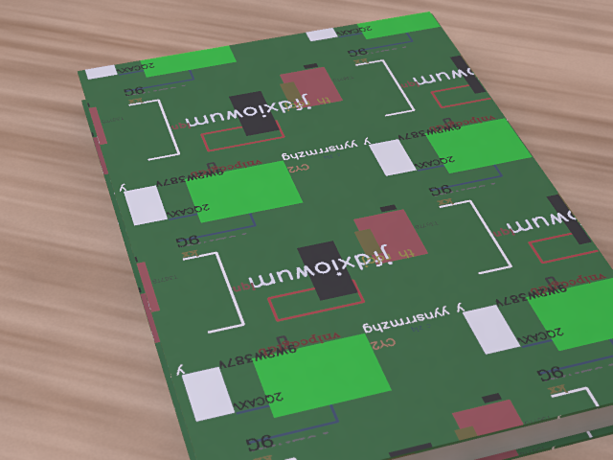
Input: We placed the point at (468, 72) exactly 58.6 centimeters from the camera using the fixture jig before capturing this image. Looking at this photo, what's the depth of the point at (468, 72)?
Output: 58.6 centimeters
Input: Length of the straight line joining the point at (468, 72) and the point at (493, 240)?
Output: 11.2 centimeters
